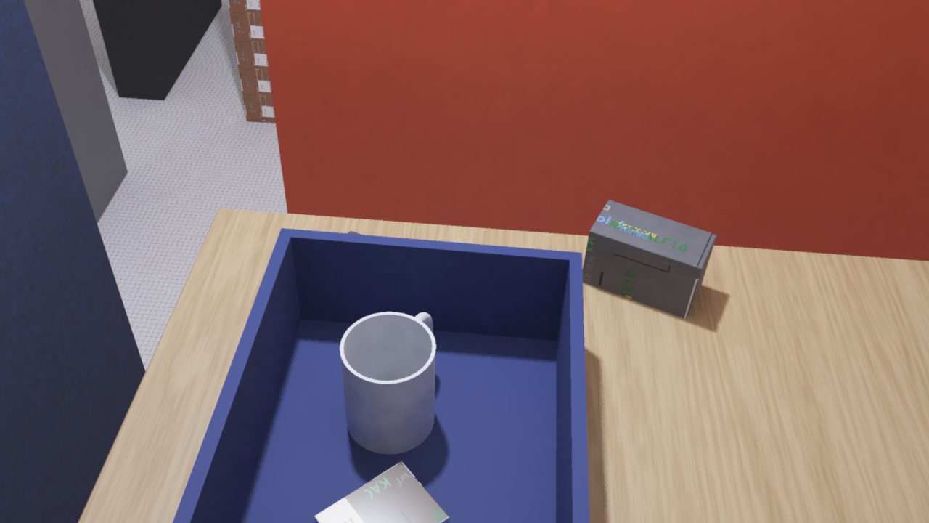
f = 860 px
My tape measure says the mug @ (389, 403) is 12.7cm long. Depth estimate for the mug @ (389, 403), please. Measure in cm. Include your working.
True size ≈ 12.7 cm (as stated)
Opposite edges: (388, 312), (388, 453)
Size in the image = 453 - 312 = 141 px
Depth = focal length · true size / size in the image = 860 · 12.7 / 141 = 77.5 cm
